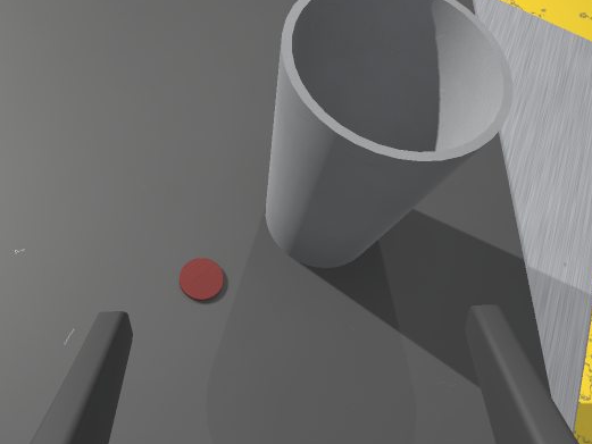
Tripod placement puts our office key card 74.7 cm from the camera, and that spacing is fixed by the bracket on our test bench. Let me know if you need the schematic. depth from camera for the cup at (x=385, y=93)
Roughly 22.6 cm from the viewpoint.
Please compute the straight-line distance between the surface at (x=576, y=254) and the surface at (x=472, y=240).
They're about 5.6 cm apart.
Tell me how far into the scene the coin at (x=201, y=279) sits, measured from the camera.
Close to 23.9 cm.
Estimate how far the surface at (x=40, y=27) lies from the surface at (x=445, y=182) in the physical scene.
Somewhere around 21.1 cm.
